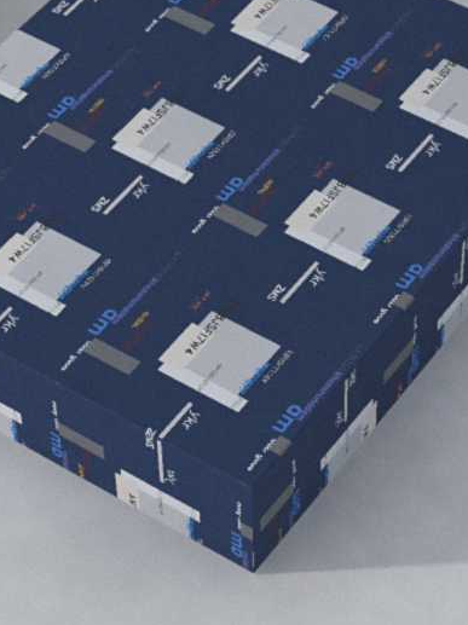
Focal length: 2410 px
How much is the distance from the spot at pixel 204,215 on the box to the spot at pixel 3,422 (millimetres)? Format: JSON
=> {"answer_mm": 115}
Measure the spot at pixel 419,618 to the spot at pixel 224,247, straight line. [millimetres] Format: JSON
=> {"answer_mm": 167}
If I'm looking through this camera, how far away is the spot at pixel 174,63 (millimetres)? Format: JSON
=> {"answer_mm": 1025}
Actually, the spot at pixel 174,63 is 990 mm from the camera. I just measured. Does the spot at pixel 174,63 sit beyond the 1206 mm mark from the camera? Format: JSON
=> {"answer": false}
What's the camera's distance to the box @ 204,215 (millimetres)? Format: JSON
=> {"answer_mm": 933}
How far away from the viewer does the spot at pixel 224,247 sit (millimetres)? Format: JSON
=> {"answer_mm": 922}
